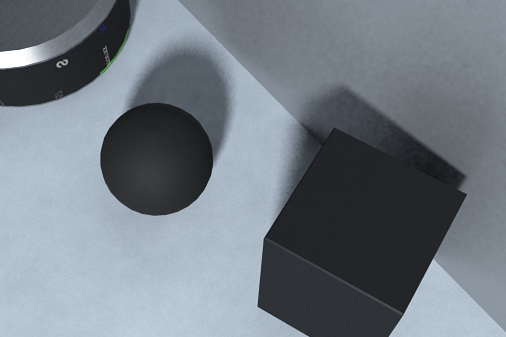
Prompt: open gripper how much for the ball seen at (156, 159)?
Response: 38 mm.

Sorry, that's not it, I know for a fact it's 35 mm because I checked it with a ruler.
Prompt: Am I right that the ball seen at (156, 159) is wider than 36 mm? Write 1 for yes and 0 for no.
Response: 0

